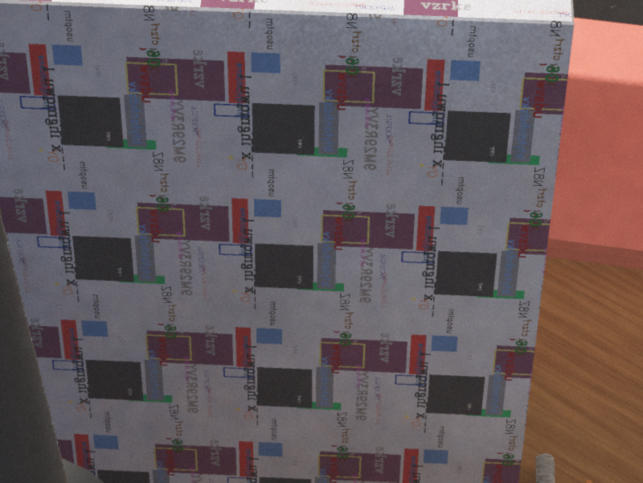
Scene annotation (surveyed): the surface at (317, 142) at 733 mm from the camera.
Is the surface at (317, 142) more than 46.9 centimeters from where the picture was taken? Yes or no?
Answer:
Yes.
